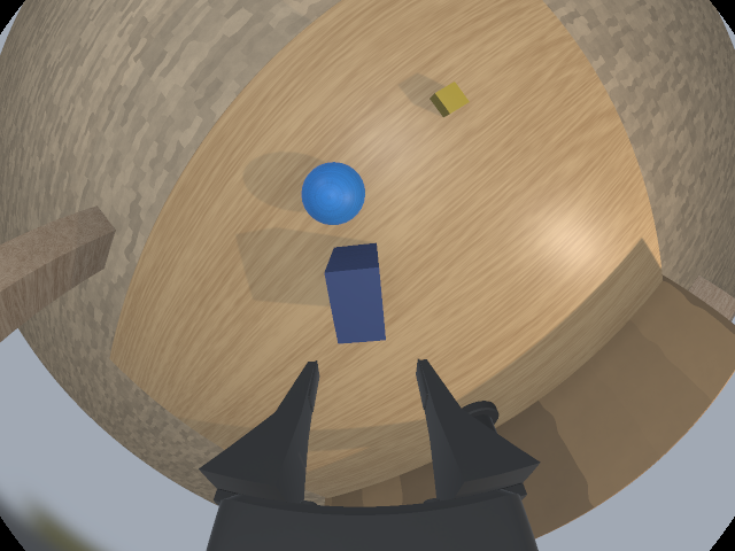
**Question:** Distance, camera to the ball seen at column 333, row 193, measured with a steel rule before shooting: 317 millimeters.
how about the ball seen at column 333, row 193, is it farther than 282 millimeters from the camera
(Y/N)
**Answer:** Y

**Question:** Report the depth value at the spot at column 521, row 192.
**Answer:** 393 millimeters from the camera.

